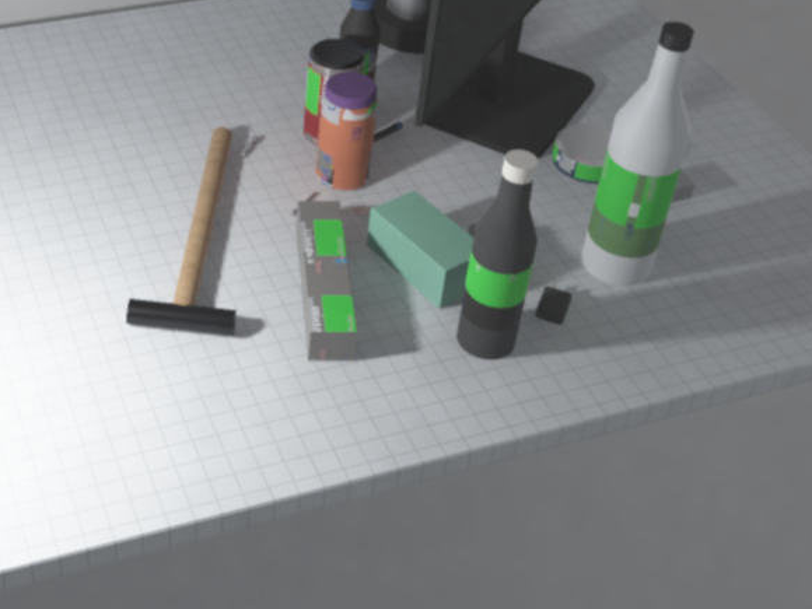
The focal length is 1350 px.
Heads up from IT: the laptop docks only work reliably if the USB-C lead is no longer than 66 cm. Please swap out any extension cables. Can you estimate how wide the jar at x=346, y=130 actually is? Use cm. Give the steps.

Distance ~ 153.5 cm
Edges: (320, 128), (373, 134)
Size in the image = sqrt((373 - 320)**2 + (134 - 128)**2) = 53 px
Physical size = distance * size in the image / focal length = 153.5 * 53 / 1350 = 6.0 cm
